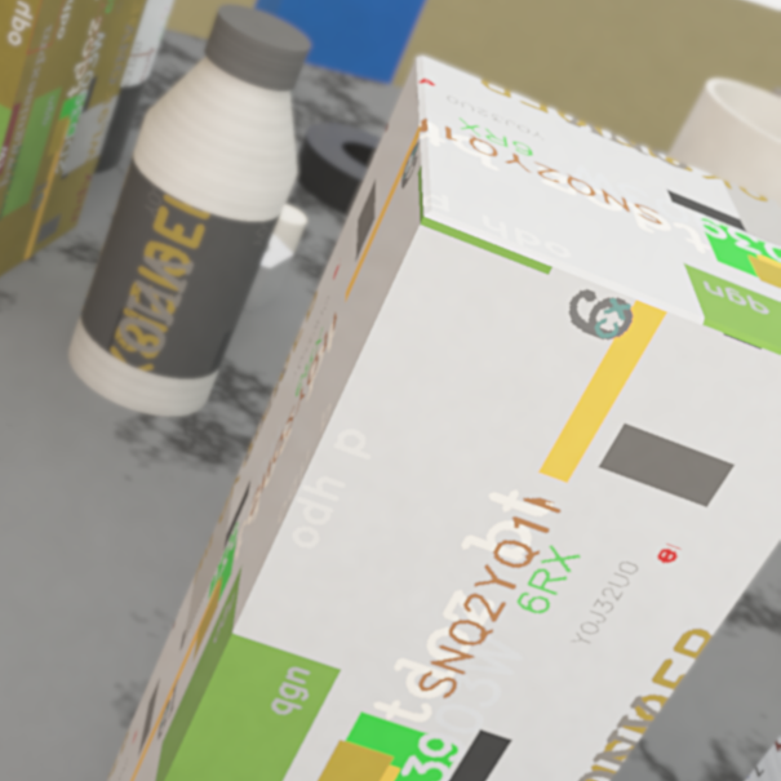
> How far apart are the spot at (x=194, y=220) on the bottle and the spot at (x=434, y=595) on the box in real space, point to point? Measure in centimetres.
Around 26.2 centimetres.
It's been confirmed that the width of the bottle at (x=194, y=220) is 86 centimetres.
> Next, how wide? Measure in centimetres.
About 5 centimetres, going by the photo. Is 86 centimetres a typo?
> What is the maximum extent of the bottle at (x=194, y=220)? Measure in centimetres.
Estimated 13.1 centimetres.
